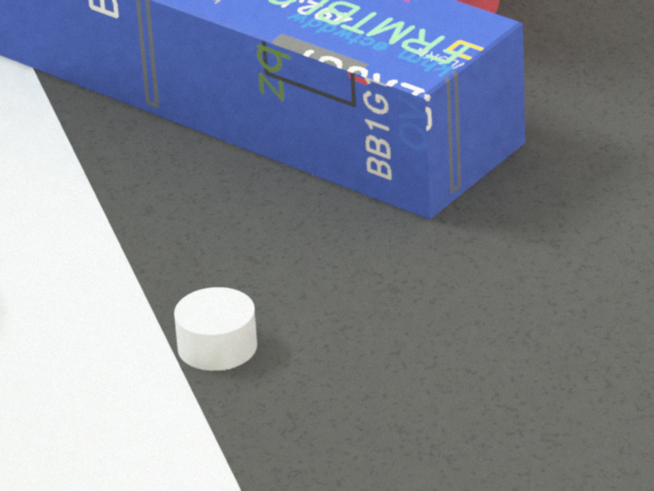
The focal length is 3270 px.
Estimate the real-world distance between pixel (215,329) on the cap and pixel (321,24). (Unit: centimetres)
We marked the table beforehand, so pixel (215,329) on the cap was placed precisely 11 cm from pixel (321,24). 11 cm
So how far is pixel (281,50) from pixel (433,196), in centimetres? About 5.9 cm
